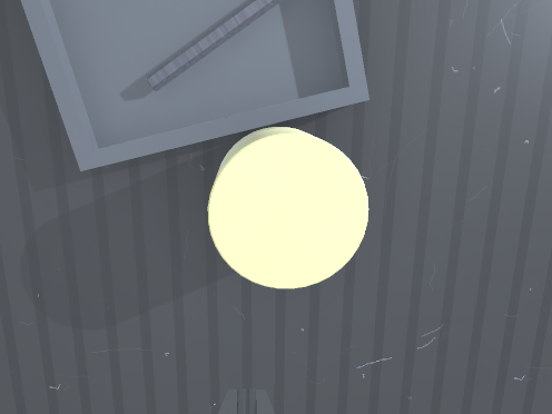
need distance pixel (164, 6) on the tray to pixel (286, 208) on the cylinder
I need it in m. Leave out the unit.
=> 0.087
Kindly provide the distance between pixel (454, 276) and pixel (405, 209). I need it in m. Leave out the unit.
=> 0.039
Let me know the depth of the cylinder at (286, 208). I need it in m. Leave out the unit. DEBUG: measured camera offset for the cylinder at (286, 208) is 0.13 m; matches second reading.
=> 0.13
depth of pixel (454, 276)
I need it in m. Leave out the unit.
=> 0.185
